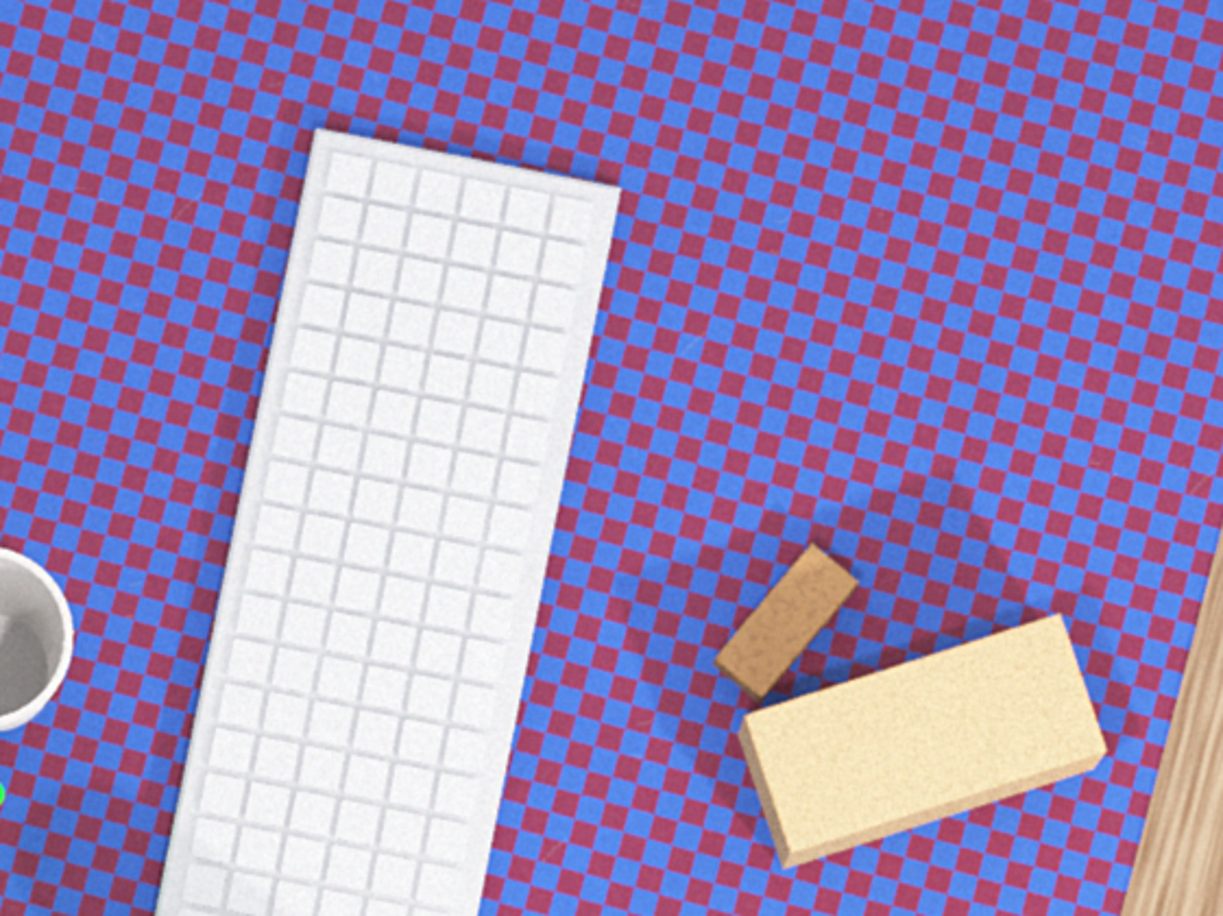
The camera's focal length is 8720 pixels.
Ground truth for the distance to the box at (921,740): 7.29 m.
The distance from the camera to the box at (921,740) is 7.29 m.
